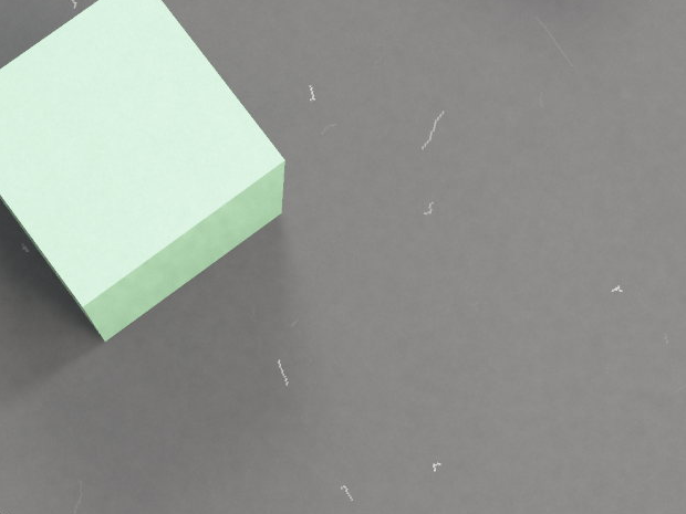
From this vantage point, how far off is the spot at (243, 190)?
~9.7 inches
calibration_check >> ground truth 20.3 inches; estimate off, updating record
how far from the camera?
20.3 inches
